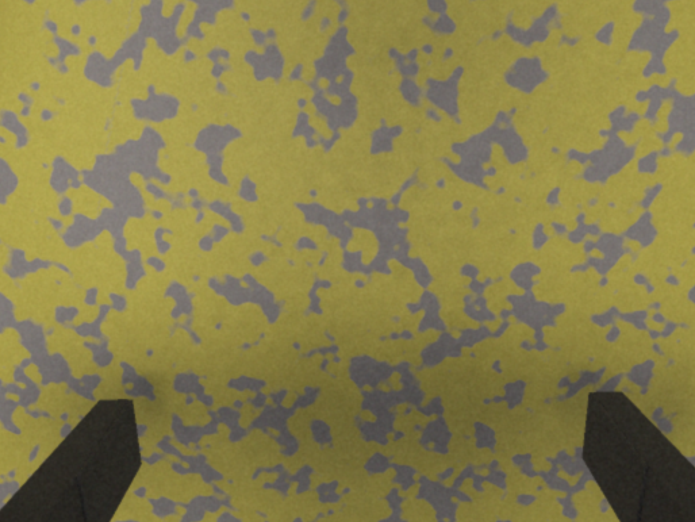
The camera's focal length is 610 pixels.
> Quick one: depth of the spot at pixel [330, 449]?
14.4cm, roughly.
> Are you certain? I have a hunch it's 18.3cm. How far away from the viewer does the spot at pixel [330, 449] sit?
It's roughly 14.4cm from the lens.
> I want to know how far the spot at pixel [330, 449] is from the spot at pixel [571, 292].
Straight line: 6.6cm.
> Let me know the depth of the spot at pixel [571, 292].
Roughly 13cm from the viewpoint.
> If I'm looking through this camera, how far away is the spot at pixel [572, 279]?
Somewhere near 12.9cm.
